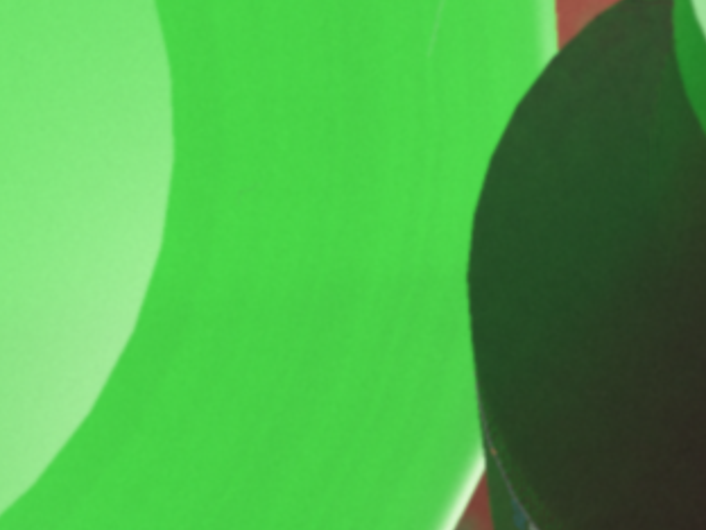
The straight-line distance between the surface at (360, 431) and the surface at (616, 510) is 13.5 cm.
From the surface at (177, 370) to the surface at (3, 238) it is 2.8 cm.
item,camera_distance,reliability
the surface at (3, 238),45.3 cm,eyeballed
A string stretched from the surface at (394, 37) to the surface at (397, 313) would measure 3.4 cm.
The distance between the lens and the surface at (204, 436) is 43.2 cm.
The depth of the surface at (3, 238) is 44.4 cm.
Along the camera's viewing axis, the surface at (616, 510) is 29 cm out.
